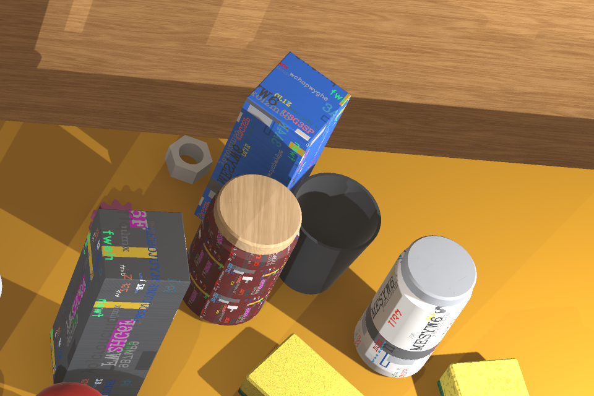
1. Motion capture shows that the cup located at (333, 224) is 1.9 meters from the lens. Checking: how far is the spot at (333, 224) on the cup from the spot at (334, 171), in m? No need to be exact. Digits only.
0.1
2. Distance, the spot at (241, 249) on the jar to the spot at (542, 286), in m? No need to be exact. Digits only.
0.4
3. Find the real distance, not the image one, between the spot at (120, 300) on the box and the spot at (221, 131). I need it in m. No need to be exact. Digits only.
0.6
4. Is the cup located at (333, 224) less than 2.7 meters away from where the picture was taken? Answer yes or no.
Yes
